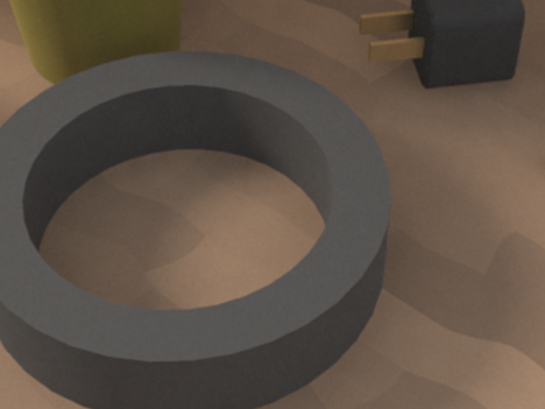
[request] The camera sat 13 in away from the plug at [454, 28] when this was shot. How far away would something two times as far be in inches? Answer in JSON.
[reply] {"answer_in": 26}
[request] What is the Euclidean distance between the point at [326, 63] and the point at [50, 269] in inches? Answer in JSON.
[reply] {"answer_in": 4.7}
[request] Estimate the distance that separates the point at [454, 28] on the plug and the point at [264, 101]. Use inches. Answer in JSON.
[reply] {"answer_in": 2.3}
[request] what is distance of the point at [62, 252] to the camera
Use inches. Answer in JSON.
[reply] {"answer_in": 12.1}
